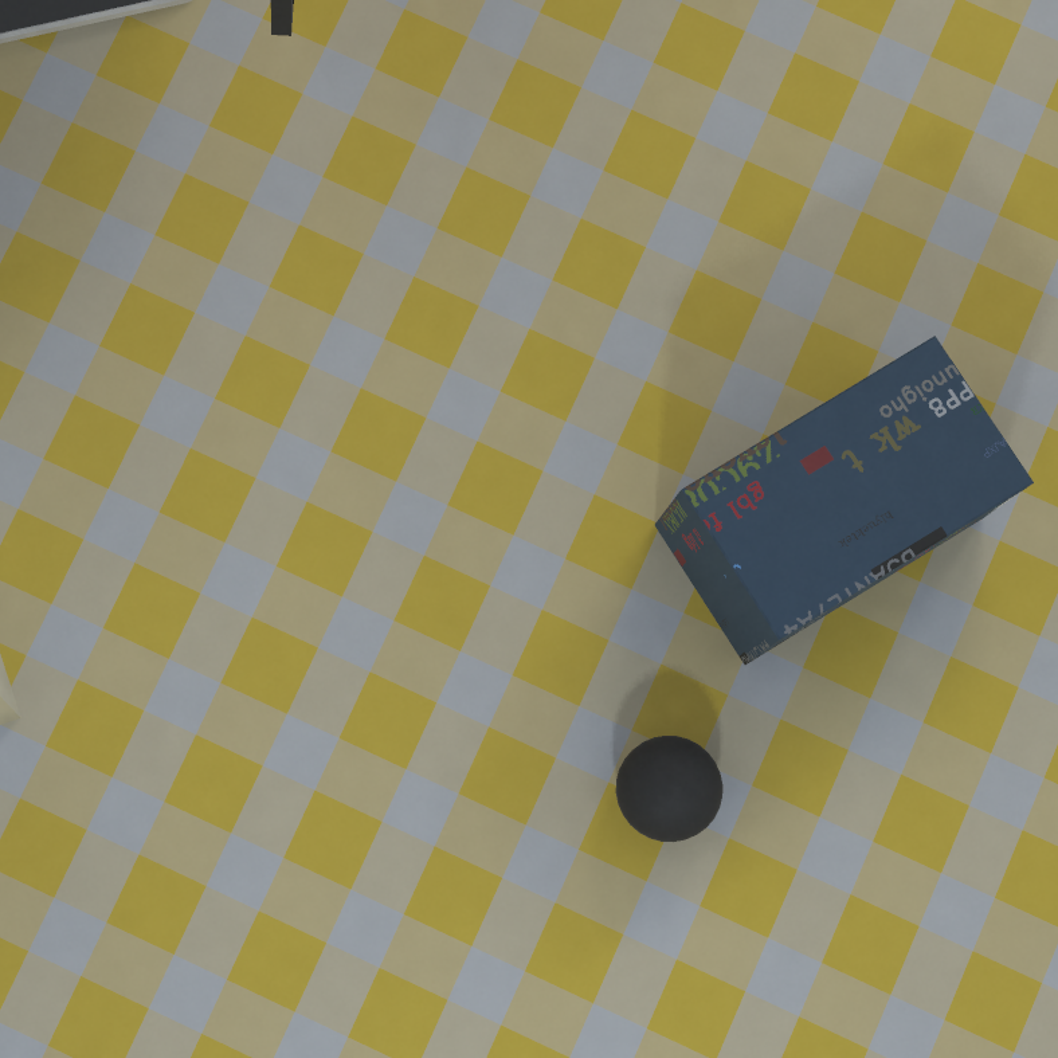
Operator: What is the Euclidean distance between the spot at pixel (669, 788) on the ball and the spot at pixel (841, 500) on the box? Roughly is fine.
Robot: Around 13 cm, point to point.
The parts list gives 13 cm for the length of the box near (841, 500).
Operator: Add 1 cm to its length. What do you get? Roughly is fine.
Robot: That comes to 14 cm.
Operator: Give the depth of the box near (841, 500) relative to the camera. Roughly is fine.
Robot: The depth is 96 cm.
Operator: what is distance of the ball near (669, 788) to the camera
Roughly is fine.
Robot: The depth is 97 cm.
